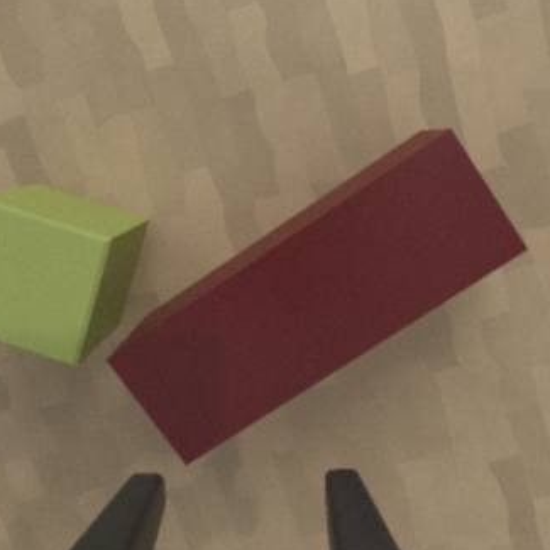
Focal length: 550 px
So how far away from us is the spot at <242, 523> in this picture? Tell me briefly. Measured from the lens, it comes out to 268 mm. 268 mm from the camera.
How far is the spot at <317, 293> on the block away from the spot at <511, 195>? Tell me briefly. I get 99 mm.
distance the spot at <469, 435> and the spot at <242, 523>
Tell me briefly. It comes to 111 mm.
